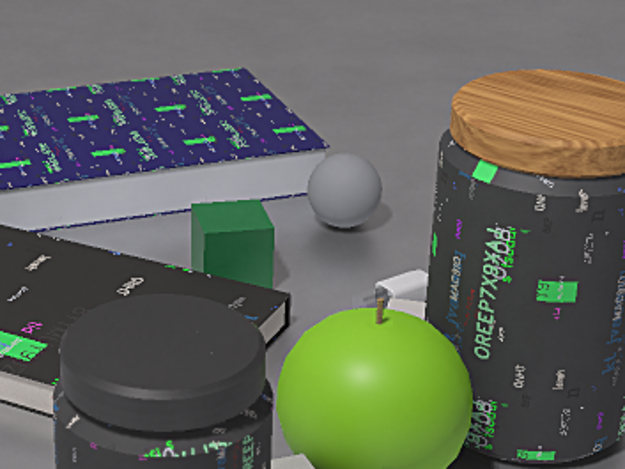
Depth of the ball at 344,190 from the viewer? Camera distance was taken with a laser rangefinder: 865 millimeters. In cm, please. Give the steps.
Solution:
Distance ~ 86.5 cm (given)
Answer: 86.5 cm
